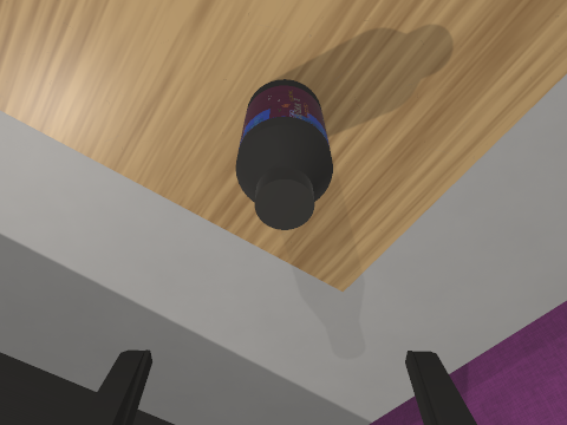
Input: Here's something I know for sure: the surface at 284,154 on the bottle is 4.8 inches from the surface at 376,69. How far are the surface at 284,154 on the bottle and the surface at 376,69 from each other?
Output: 4.8 inches.
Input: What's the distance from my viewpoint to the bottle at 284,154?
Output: 8.9 inches.
